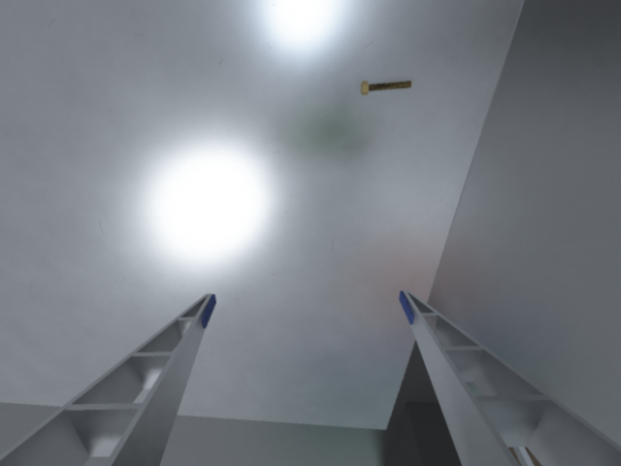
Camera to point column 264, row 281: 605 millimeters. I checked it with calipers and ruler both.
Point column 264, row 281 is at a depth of 605 millimeters.
